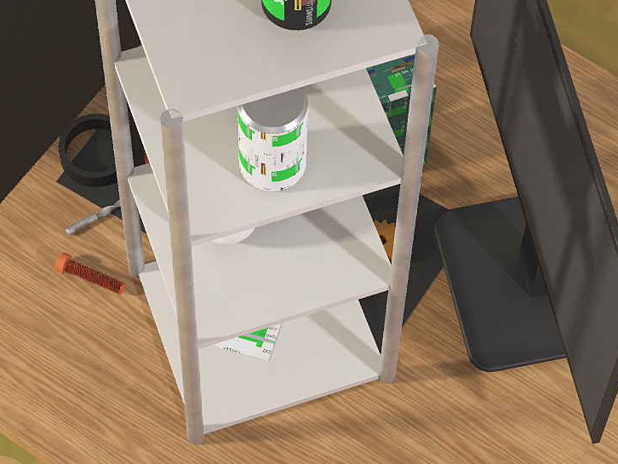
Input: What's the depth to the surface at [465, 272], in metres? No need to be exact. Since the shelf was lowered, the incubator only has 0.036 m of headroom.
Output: 2.6 m
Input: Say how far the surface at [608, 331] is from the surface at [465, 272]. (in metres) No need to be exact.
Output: 0.4 m
